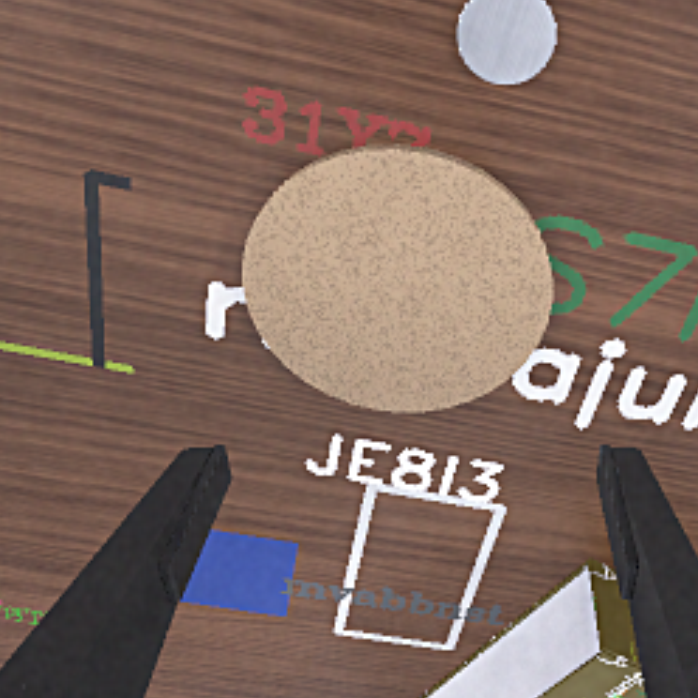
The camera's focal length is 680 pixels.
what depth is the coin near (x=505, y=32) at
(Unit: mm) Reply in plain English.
The coin near (x=505, y=32) is at a depth of 147 mm.
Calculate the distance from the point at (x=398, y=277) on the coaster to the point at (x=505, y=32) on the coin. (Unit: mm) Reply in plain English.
The segment joining the point at (x=398, y=277) on the coaster and the point at (x=505, y=32) on the coin has a length of 72 mm.
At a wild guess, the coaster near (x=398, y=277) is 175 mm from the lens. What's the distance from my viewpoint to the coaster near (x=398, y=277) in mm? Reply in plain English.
The distance from the camera to the coaster near (x=398, y=277) is 191 mm.
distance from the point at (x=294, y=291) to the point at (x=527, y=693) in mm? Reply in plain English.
Between the point at (x=294, y=291) and the point at (x=527, y=693), the distance is 174 mm.
